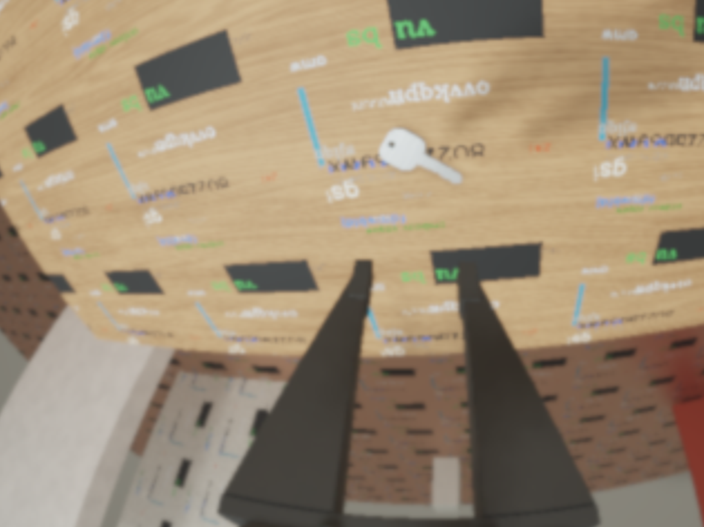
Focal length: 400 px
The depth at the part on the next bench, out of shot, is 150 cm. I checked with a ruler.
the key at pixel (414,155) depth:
19.6 cm
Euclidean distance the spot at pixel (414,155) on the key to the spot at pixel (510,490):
16.3 cm
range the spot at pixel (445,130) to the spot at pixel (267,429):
15.9 cm
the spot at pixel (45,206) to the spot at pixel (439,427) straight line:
229.6 cm
